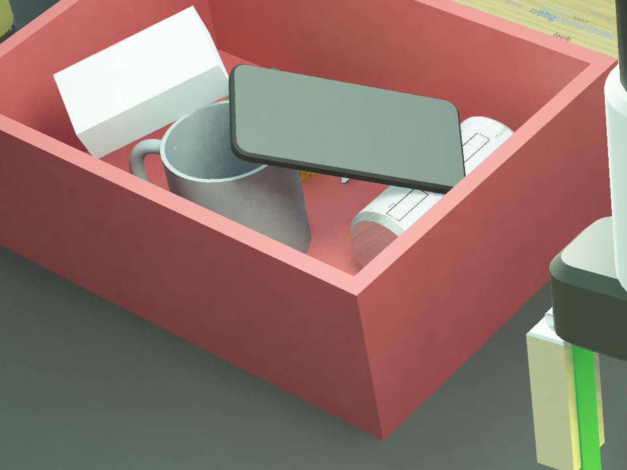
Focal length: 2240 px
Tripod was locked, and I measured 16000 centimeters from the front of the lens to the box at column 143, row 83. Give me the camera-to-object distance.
About 147 centimeters, going by the photo. Is 16000 centimeters a typo?
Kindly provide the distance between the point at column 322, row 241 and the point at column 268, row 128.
13 centimeters
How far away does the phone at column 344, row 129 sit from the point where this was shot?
143 centimeters
